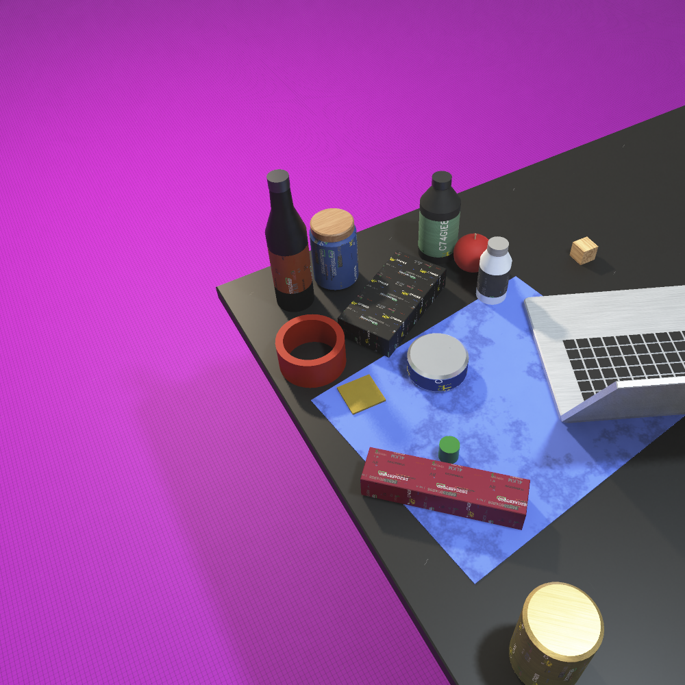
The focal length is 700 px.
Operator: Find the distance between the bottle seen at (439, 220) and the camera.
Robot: It's 42.3 inches away.
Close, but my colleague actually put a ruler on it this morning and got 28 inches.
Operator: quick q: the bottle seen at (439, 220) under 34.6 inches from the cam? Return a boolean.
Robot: true
